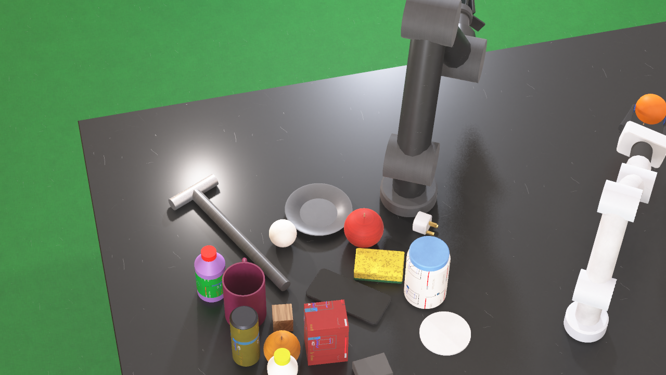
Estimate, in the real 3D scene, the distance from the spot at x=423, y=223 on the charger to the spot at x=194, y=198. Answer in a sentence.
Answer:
I get 0.48m.
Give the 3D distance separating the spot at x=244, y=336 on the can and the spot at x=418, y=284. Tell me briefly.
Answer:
Somewhere around 0.36m.
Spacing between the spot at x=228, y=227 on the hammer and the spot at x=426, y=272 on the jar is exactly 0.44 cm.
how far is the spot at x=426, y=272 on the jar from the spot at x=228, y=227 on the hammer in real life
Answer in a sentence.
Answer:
0.44 cm can't be right. It looks like about 0.44m.
